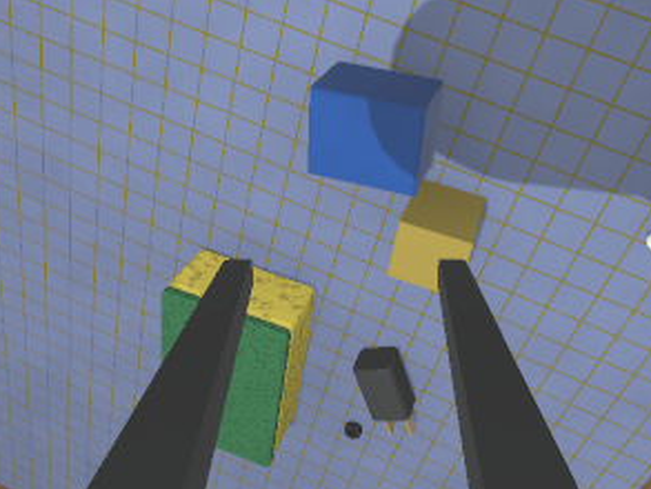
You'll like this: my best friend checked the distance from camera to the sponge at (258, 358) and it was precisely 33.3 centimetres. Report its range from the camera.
33.3 centimetres
